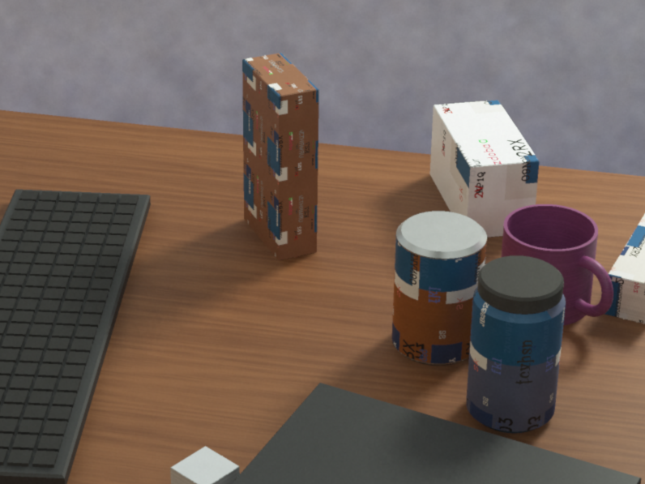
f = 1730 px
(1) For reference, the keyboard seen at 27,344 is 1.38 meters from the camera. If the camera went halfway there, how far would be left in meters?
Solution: 0.69 meters
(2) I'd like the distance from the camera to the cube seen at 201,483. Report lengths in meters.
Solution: 1.2 meters
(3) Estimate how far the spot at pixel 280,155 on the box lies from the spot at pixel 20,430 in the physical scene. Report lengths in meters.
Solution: 0.34 meters
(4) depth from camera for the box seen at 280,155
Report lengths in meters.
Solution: 1.48 meters
